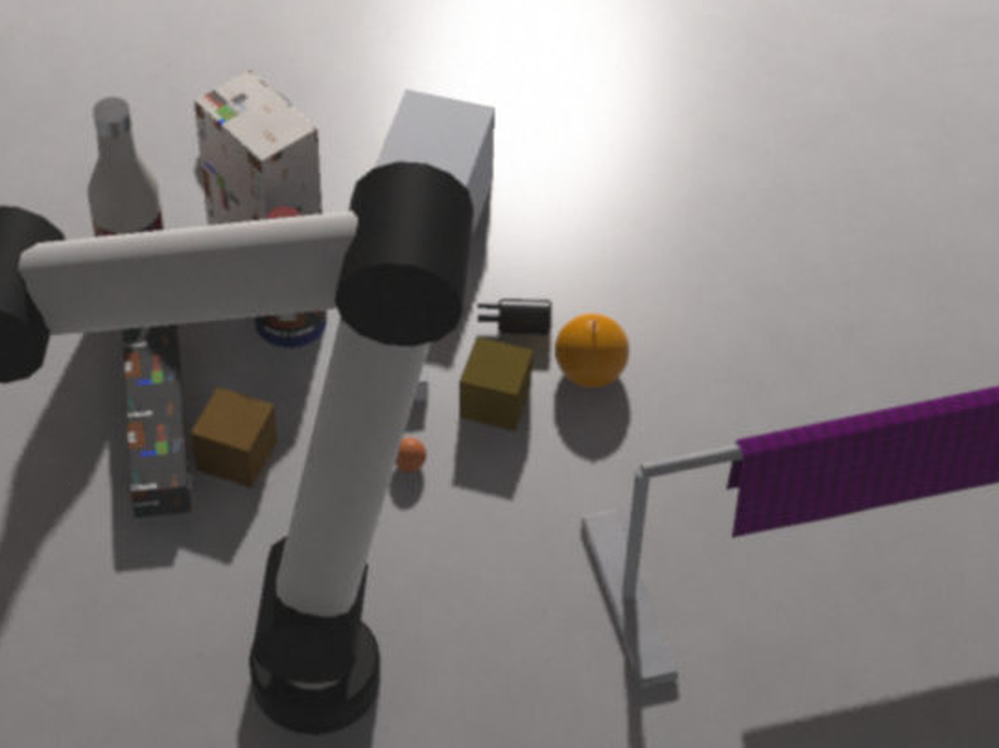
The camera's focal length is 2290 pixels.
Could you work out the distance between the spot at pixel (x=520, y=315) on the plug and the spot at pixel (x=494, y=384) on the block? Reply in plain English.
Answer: They're about 0.1 m apart.
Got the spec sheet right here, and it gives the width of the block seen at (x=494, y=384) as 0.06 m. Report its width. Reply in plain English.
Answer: 0.06 m wide.
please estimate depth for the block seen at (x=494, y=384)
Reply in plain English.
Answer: 2.01 m from the camera.
